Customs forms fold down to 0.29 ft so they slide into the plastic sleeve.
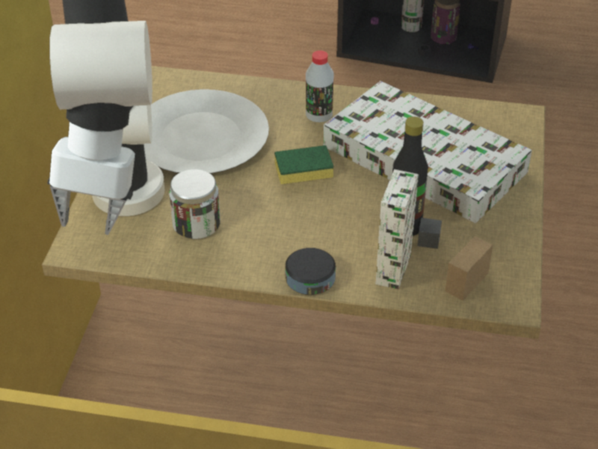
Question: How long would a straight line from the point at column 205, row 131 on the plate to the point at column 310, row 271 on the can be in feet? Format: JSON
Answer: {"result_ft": 1.5}

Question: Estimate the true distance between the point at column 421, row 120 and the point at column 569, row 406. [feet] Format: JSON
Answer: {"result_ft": 3.6}

